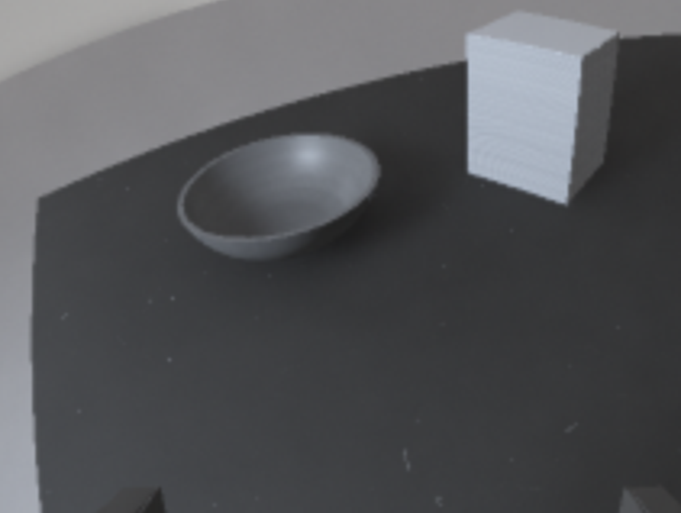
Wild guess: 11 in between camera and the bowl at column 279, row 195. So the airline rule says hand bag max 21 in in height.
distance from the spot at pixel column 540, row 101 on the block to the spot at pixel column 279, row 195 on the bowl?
6 in
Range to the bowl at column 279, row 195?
13.4 in
